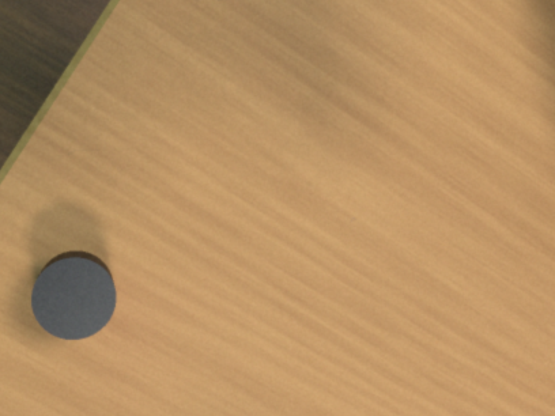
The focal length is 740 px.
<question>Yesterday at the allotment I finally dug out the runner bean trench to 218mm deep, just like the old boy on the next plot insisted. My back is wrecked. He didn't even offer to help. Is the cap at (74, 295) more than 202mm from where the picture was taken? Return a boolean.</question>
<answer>false</answer>
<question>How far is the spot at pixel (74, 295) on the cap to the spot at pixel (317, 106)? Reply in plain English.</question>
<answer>The segment joining the spot at pixel (74, 295) on the cap and the spot at pixel (317, 106) has a length of 76mm.</answer>
